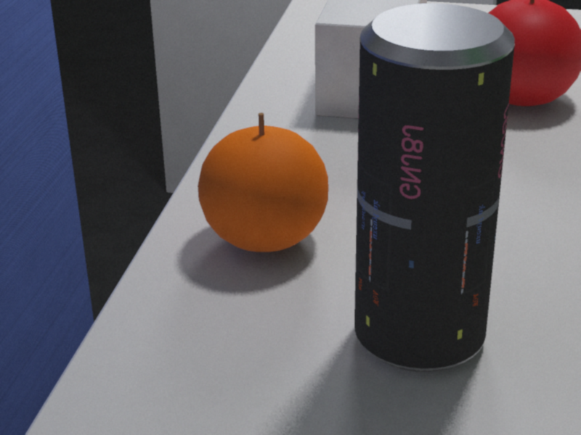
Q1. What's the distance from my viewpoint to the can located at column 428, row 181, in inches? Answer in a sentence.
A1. The scene depth at the can located at column 428, row 181 is 14.6 inches.

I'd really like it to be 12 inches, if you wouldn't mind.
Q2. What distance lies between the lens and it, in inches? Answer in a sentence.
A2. The range from the camera to the can located at column 428, row 181 is 14.6 inches.

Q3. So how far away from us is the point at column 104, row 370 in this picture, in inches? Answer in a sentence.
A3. The point at column 104, row 370 sits 16.6 inches from the camera.

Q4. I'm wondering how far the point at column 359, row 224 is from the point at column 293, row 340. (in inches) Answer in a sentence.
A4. Measured in 3D, the distance from the point at column 293, row 340 to the point at column 359, row 224 is 2.5 inches.

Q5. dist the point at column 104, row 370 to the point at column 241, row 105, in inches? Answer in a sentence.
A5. The straight-line distance between the point at column 104, row 370 and the point at column 241, row 105 is 9.8 inches.

